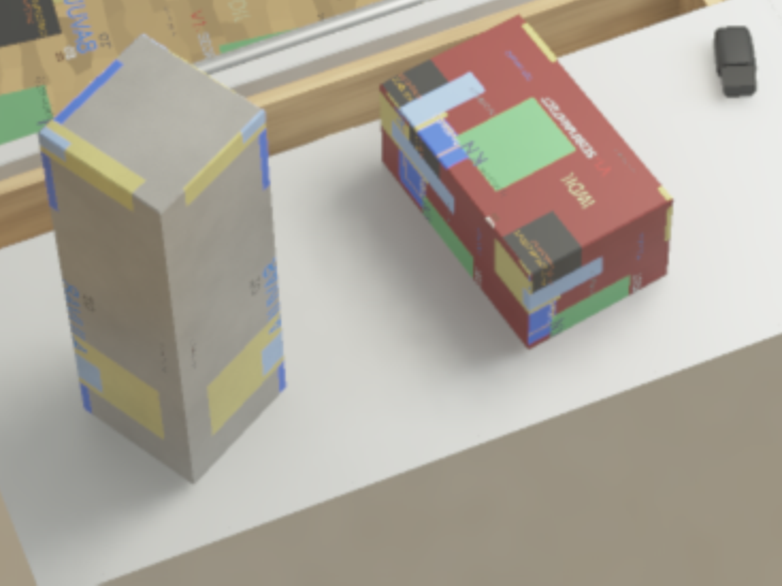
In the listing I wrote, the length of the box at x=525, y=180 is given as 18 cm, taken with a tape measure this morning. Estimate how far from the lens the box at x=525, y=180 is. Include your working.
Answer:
Real span: about 18.0 cm, as given
Endpoints: (433, 59), (620, 299)
Apparent span = sqrt((620 - 433)^2 + (299 - 59)^2) = 304 px
Focal length: about 3370 px
Depth = focal length * real span / apparent span = 3370 * 18.0 / 304 = 199.5 cm
